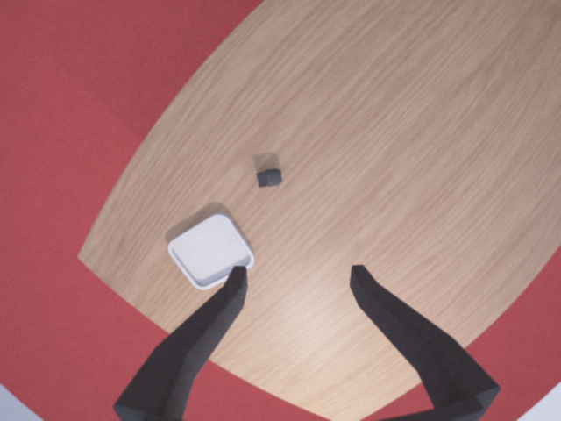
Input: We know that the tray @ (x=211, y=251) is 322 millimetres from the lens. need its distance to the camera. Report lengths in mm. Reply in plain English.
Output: The depth is 322 millimetres.
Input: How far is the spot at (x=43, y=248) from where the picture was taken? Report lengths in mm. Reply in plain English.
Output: It's 991 millimetres away.
